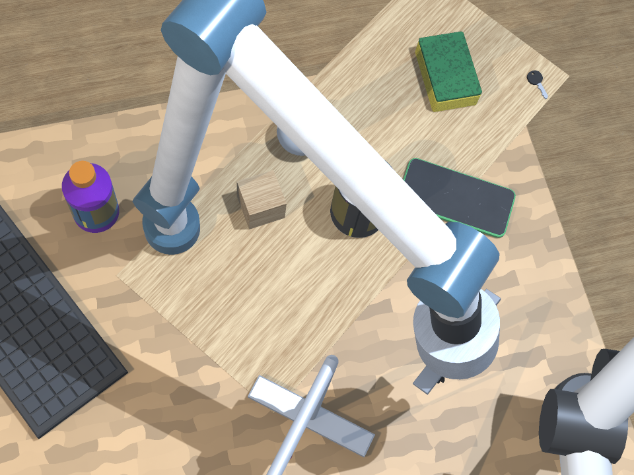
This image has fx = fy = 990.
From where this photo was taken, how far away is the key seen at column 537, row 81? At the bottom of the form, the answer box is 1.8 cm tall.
140.3 cm
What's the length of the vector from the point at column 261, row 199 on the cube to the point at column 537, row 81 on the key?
44.6 cm
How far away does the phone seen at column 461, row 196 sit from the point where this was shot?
132.6 cm
